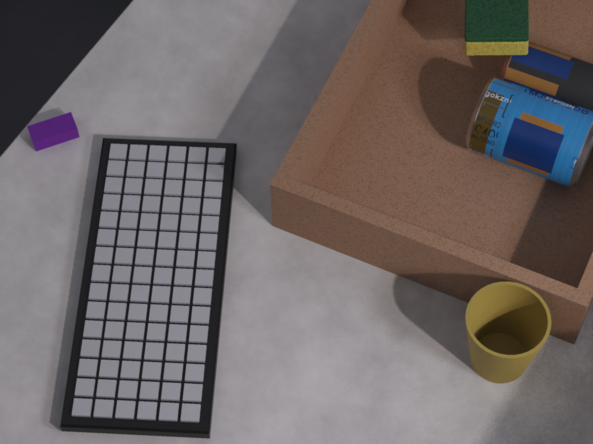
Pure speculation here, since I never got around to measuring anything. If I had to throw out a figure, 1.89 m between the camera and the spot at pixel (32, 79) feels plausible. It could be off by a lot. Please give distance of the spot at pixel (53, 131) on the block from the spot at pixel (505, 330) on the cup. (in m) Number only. 0.47
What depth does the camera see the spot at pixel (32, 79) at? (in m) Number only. 2.56
